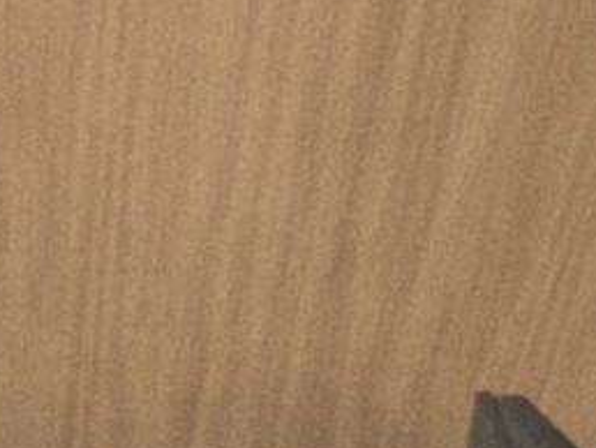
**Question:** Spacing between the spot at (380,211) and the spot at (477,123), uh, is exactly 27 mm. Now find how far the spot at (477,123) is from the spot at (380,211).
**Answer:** 27 mm

